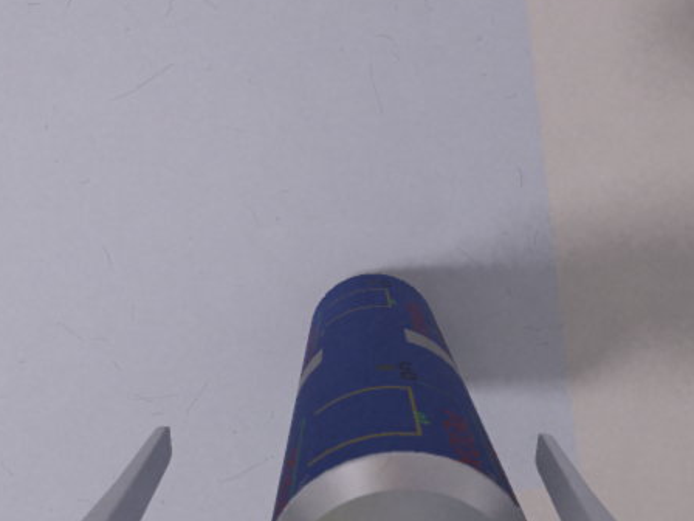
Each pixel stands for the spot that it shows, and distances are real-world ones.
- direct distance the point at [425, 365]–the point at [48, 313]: 17.4 centimetres.
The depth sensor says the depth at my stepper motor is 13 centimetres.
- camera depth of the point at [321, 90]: 20.6 centimetres.
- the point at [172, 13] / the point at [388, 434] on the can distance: 17.6 centimetres.
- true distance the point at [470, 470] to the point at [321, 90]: 15.4 centimetres.
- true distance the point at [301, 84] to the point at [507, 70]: 8 centimetres.
